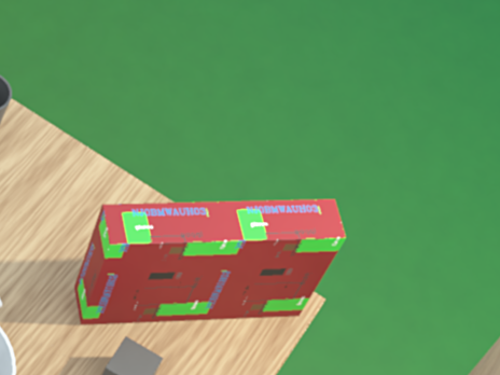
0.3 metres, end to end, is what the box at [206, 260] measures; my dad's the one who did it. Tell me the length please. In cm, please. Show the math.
Real size ≈ 30.0 cm (from the question)
There's nothing to calculate: the length is 30.0 cm.
